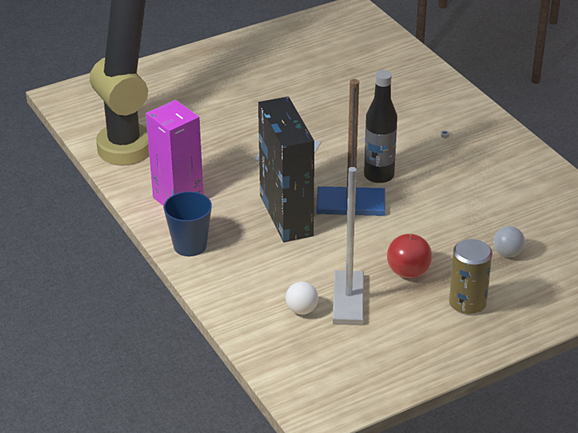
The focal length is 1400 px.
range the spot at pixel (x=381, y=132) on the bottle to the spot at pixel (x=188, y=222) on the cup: 0.4 meters
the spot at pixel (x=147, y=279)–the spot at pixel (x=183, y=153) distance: 1.2 meters
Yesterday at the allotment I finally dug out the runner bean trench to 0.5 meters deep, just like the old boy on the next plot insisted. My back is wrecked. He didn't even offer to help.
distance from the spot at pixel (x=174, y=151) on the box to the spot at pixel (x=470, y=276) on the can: 0.6 meters
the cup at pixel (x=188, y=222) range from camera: 2.5 meters
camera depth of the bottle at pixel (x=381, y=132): 2.7 meters
